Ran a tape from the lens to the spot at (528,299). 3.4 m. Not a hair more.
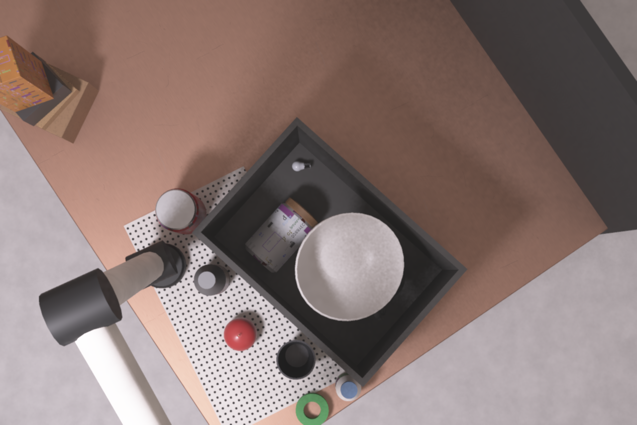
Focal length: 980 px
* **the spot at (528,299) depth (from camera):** 3.4 m.
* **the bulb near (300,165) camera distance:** 2.41 m.
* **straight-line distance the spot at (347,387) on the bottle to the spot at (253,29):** 0.91 m.
